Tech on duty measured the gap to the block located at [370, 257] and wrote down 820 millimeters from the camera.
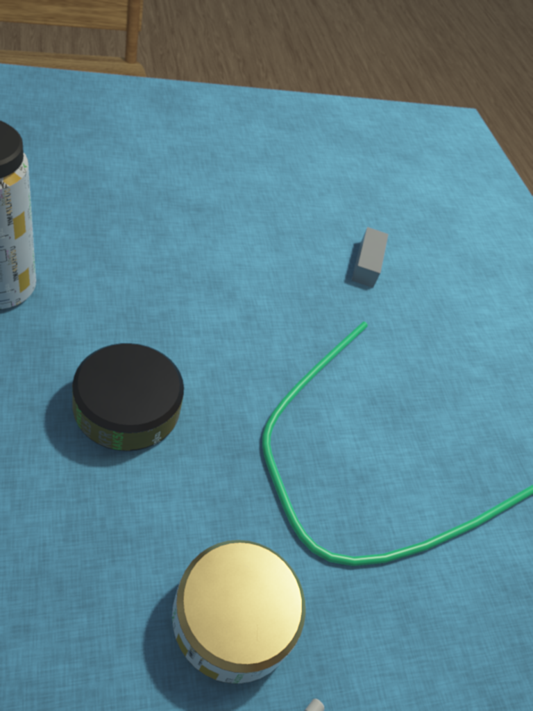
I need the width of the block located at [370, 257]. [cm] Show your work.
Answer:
Depth ≈ 82.0 cm (as stated)
Endpoints: (358, 254), (382, 260)
Size in the image = √((382 − 358)² + (260 − 254)²) = 25 px
Focal length ≈ 670 px
Physical size = depth × size in the image ÷ focal length = 82.0 × 25 ÷ 670 = 3.1 cm
